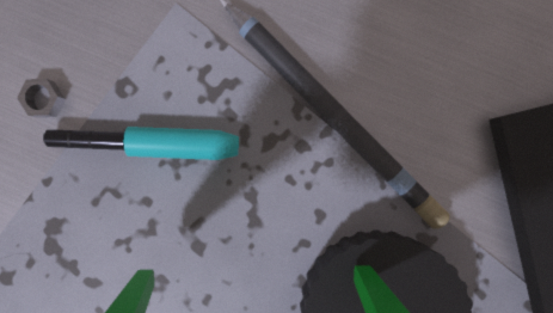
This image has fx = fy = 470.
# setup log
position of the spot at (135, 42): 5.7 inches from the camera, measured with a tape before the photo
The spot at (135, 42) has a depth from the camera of 5.7 inches.
